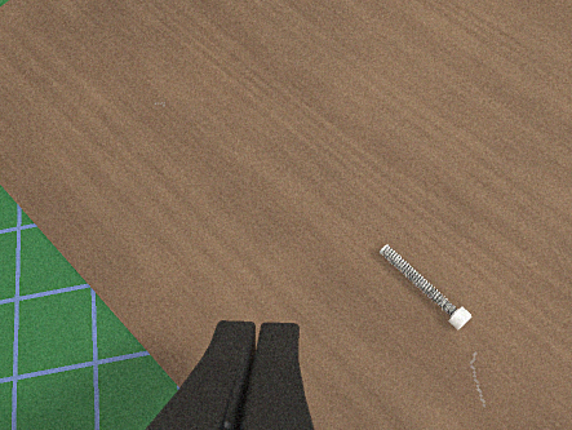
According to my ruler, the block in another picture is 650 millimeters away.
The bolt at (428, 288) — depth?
168 millimeters
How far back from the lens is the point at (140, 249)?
187 millimeters
